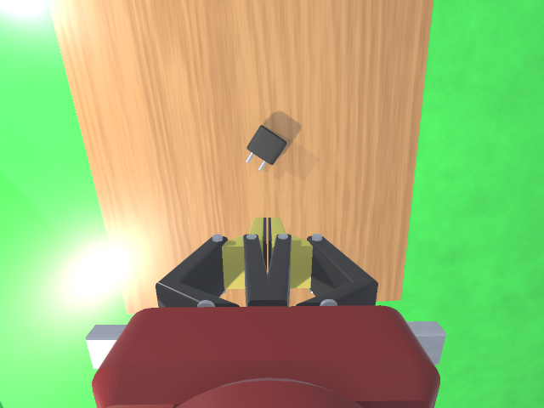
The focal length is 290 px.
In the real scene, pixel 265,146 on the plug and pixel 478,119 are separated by 11 inches, point to point.
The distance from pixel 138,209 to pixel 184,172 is 3 inches.
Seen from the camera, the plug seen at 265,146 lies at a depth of 14 inches.
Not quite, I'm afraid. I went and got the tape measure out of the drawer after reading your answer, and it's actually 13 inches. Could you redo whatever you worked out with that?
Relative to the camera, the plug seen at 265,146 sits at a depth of 13 inches.
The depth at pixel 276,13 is 12 inches.
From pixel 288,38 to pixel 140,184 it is 10 inches.
